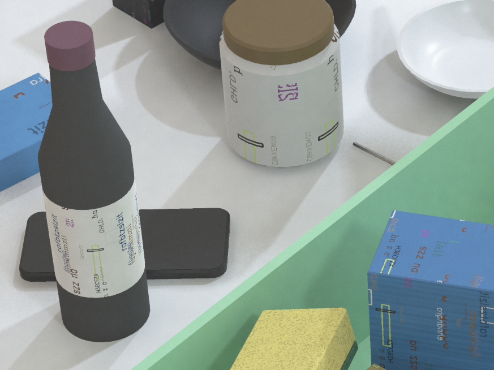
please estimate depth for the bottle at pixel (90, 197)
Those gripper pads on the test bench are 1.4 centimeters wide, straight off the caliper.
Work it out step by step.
Actual size ≈ 6.0 cm
Opposite edges: (41, 187), (134, 175)
Apparent size = √((134 − 41)² + (187 − 175)²) = 94 px
Focal length ≈ 2460 px
Distance = focal length × actual size / apparent size = 2460 × 6.0 / 94 = 157.0 cm
